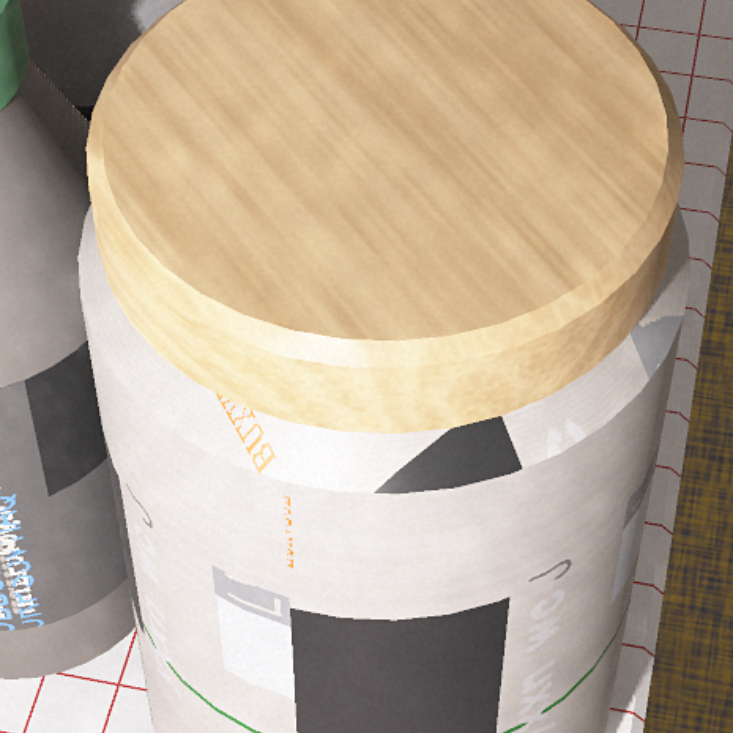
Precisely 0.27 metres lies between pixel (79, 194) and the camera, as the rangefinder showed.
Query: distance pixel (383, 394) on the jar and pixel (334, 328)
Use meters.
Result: about 0.01 metres
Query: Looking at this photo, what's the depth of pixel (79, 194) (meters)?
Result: 0.27 metres
